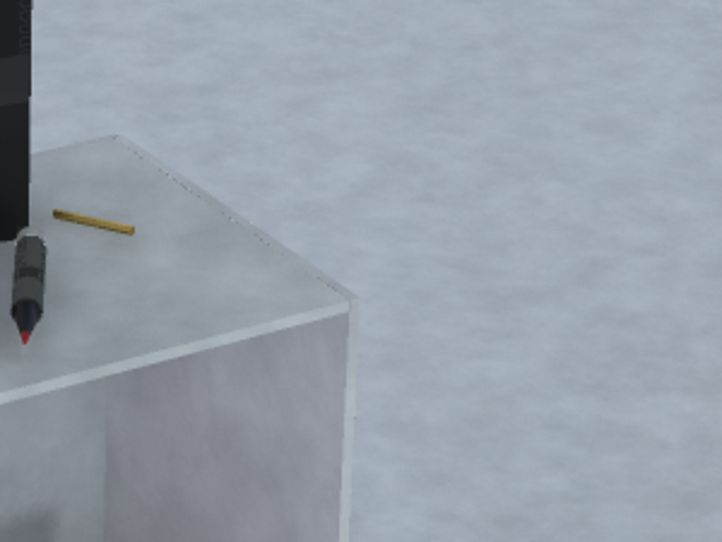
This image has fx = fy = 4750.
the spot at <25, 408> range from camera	296 centimeters
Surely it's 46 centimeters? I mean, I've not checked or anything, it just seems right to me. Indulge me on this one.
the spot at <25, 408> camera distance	296 centimeters
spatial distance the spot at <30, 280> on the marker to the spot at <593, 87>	412 centimeters
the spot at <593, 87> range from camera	678 centimeters
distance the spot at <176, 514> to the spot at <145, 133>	363 centimeters
